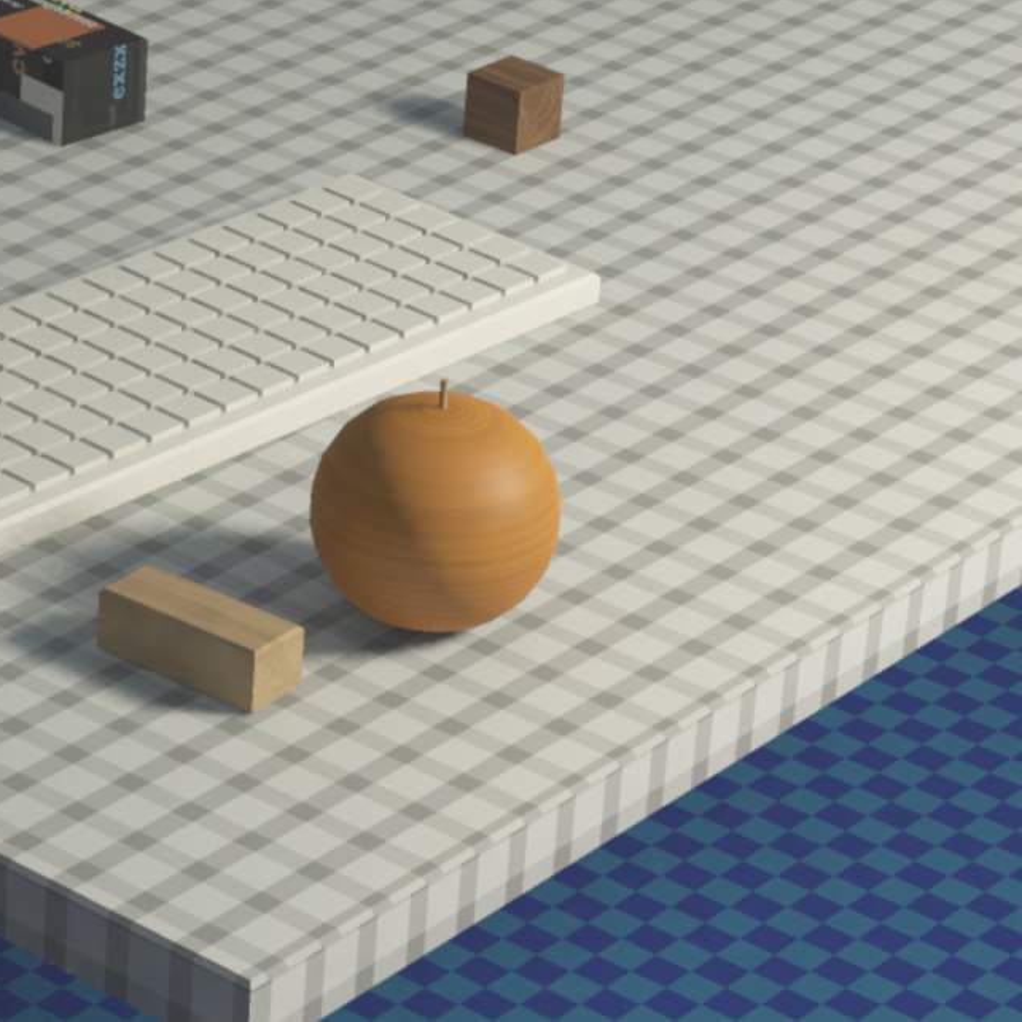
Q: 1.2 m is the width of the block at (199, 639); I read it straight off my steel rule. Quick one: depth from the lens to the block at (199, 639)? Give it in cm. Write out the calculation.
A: 1.2 m can't be right, so I'll go by the picture.
Physical size ≈ 3.3 cm
Edge pixels: (181, 683), (218, 592)
Size in pixels = sqrt((218 - 181)^2 + (683 - 592)^2) = 98 px
Focal length ≈ 4810 px
Depth = focal length * physical size / size in pixels = 4810 * 3.3 / 98 = 162.0 cm
